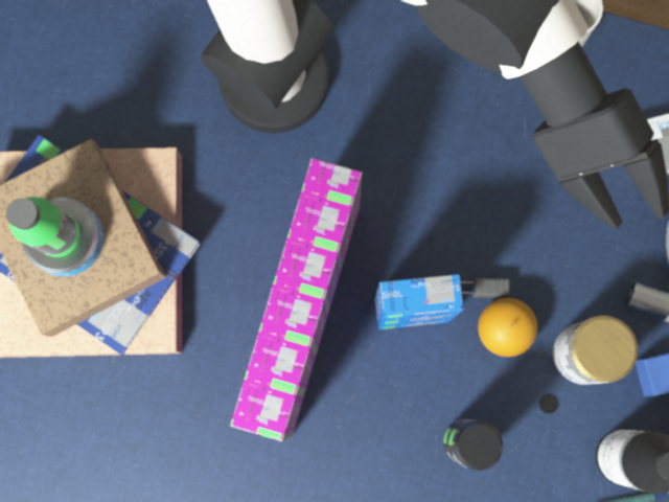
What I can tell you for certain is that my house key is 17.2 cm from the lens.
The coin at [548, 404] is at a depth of 125.2 cm.
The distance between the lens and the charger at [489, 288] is 124.8 cm.
